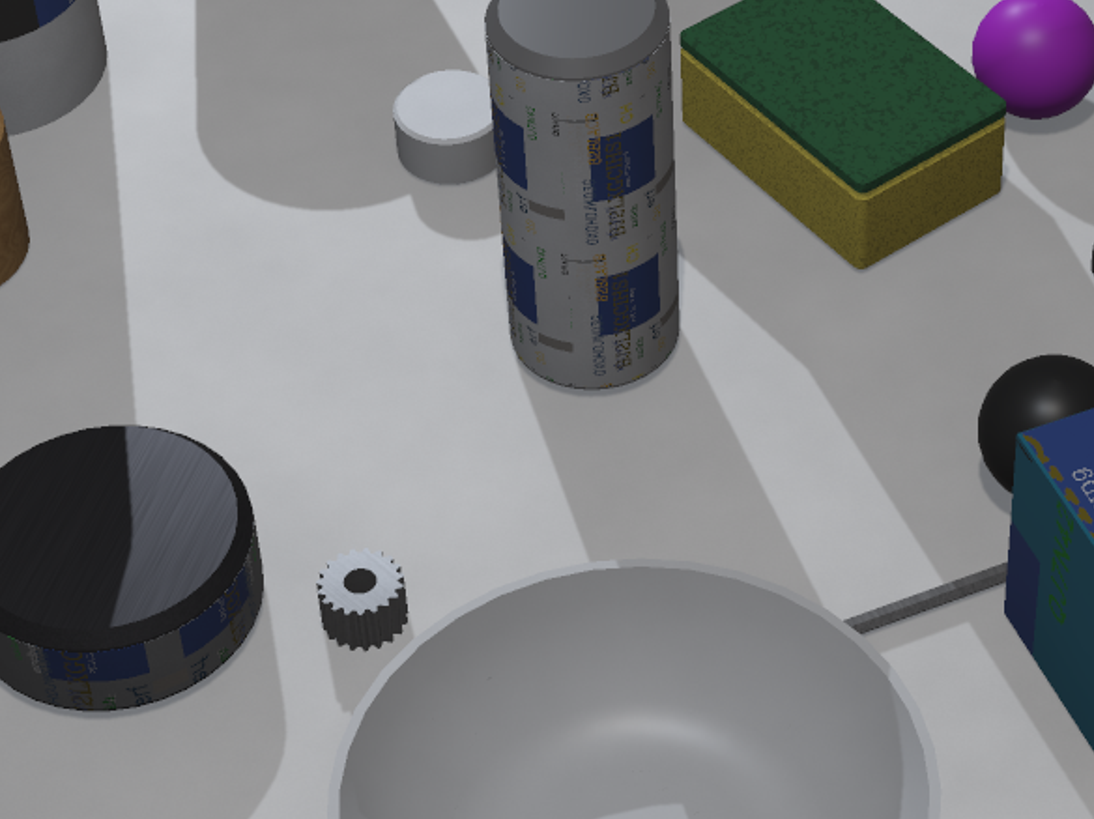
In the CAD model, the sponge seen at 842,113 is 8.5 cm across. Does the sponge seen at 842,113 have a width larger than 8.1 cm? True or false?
True

